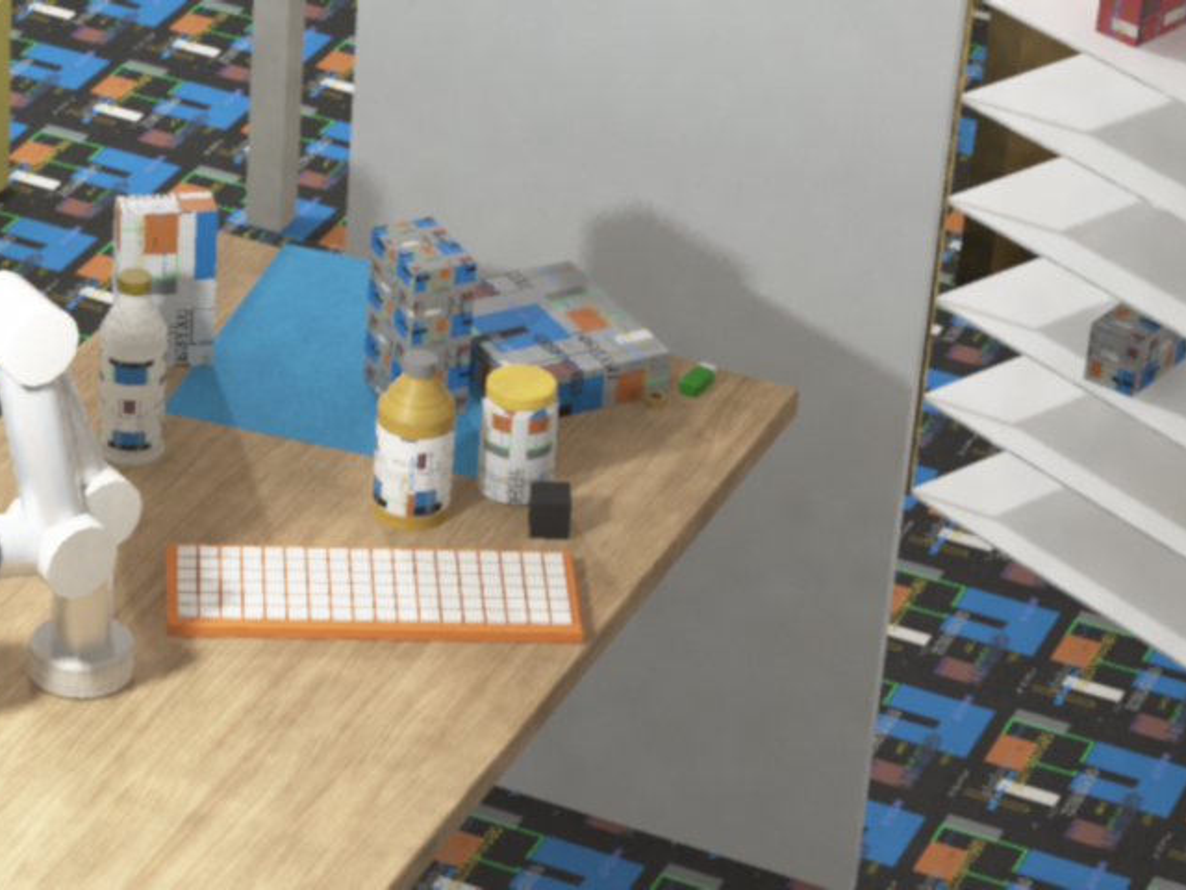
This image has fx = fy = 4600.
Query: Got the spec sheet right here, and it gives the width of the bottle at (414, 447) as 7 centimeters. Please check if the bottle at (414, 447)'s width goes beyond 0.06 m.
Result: Yes
